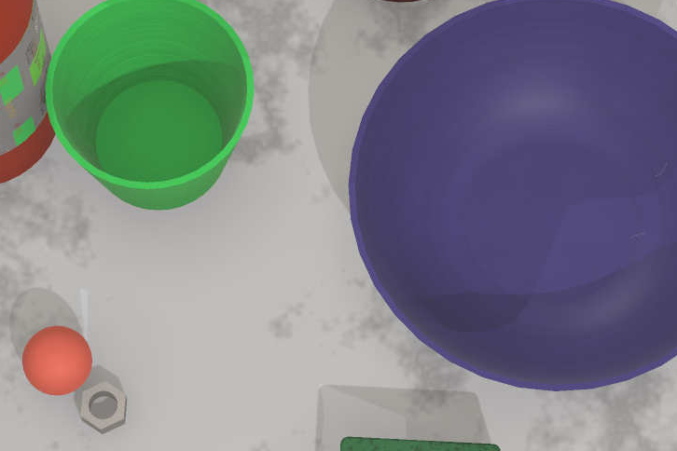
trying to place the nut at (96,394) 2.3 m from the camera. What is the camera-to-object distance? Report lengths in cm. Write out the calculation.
Actual span ≈ 1.9 cm
Endpoints: (81, 405), (125, 409)
Apparent span = √((125 − 81)² + (409 − 405)²) = 44 px
Focal length ≈ 3780 px
Depth = focal length × actual span ÷ apparent span = 3780 × 1.9 ÷ 44 = 163.2 cm
